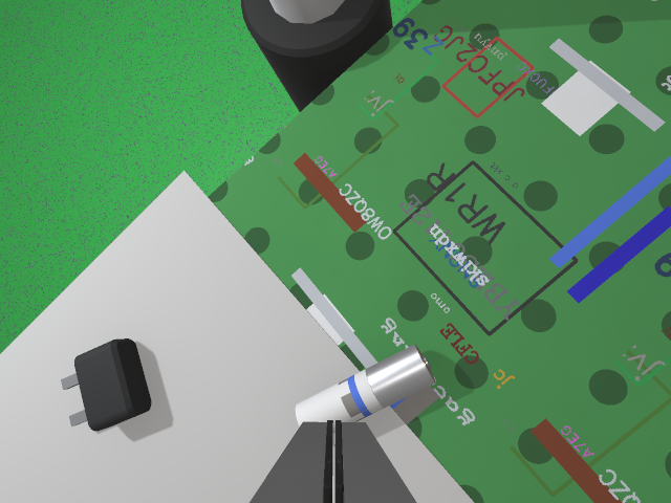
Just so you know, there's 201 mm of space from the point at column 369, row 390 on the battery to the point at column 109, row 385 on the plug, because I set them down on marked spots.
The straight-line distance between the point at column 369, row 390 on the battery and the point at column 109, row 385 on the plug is 201 mm.
